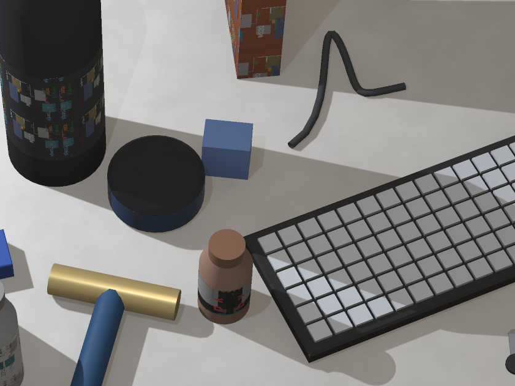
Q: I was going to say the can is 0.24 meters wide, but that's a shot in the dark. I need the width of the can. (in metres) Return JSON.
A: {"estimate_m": 0.08}
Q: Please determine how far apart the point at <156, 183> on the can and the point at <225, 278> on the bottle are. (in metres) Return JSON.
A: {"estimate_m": 0.13}
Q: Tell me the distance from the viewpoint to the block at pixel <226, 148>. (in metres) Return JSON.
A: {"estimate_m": 1.65}
